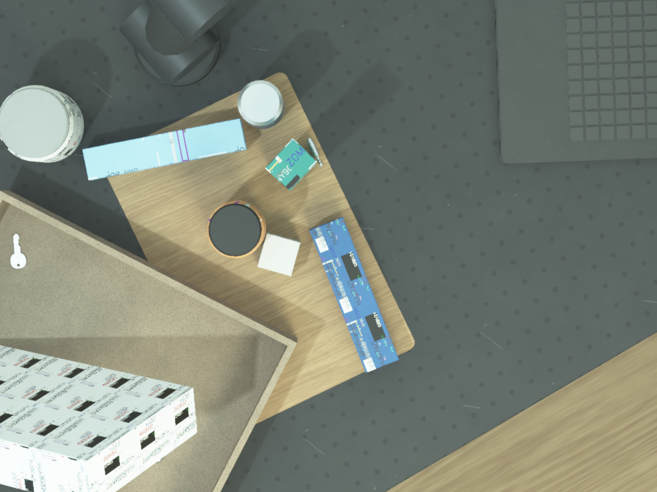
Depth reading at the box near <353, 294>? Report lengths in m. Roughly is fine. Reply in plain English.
Estimated at 2.4 m.
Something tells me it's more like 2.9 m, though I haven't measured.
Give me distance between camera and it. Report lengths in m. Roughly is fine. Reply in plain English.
The depth is 2.4 m.
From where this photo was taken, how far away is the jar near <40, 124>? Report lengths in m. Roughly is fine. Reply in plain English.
About 2.3 m.
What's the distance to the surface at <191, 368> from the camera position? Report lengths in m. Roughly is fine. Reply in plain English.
It's roughly 2.4 m from the lens.
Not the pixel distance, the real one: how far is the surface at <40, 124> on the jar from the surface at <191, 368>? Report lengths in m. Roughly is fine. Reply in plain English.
Roughly 0.4 m in a straight line.
